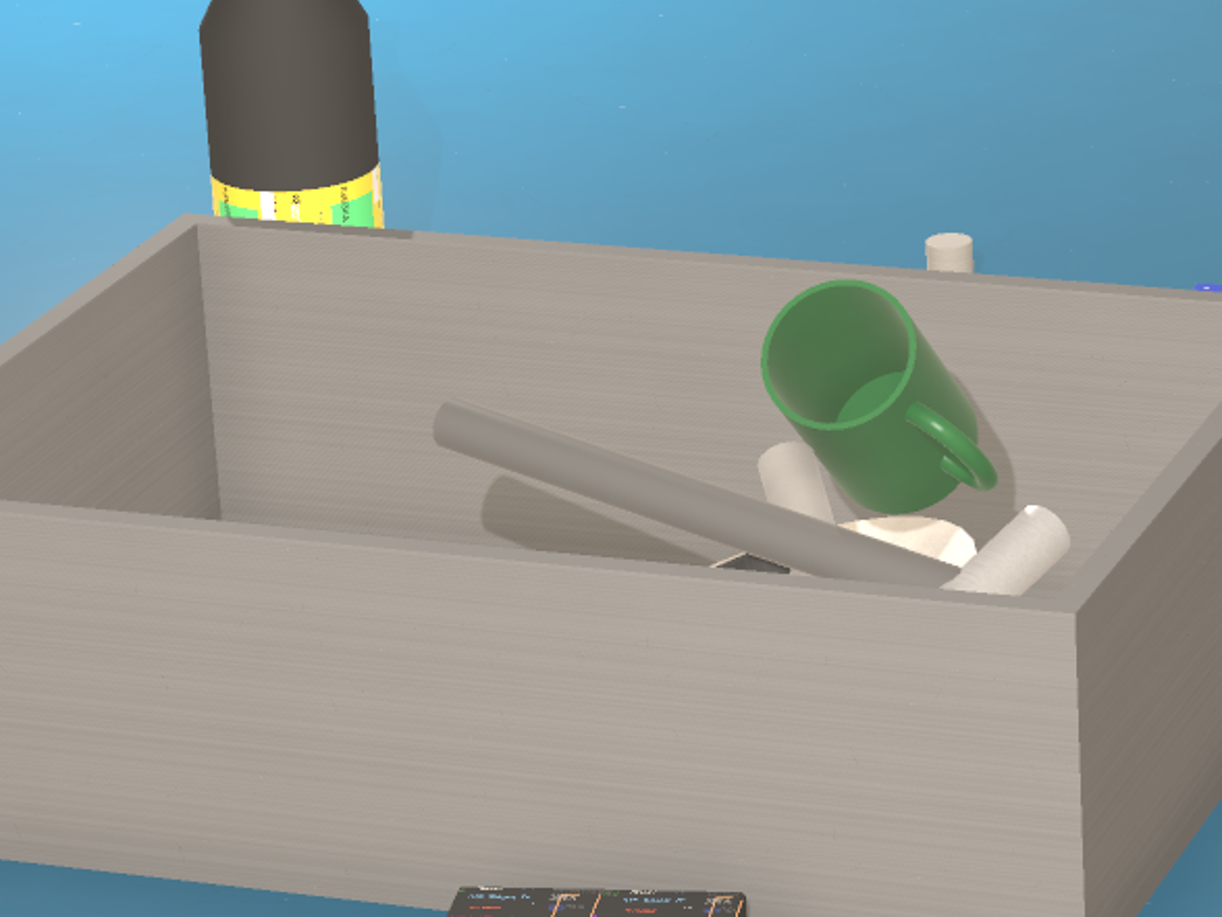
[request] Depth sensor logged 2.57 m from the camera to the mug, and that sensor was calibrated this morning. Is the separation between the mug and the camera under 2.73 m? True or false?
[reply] True.
